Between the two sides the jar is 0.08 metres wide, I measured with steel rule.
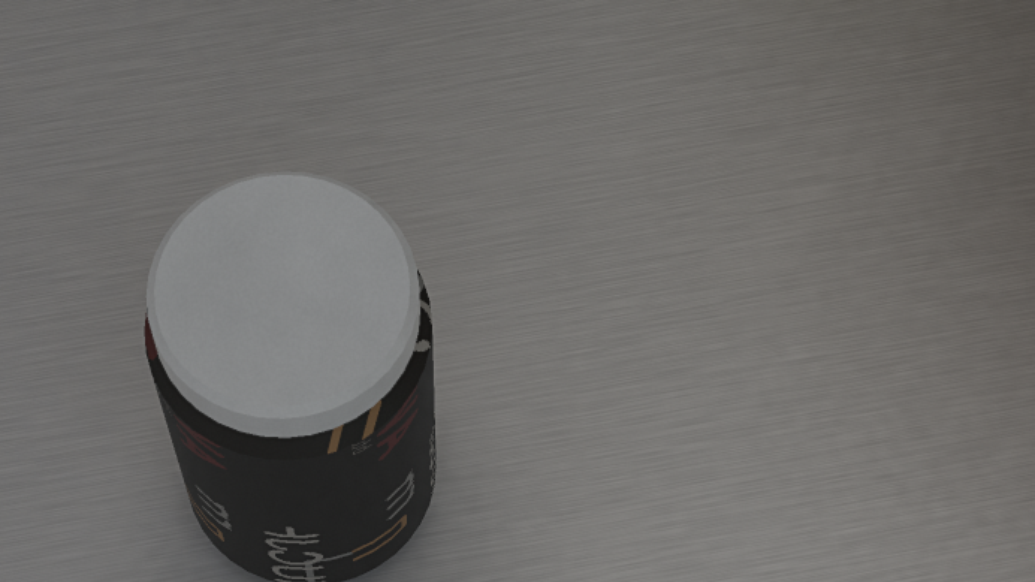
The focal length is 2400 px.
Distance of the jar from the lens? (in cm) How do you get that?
Real size = 8.0 cm, as given
Endpoints: (164, 418), (431, 338)
Size in the image = √((431 - 164)² + (418 - 338)²) = 279 px
Depth = focal length · real size / size in the image = 2400 · 8.0 / 279 = 68.8 cm
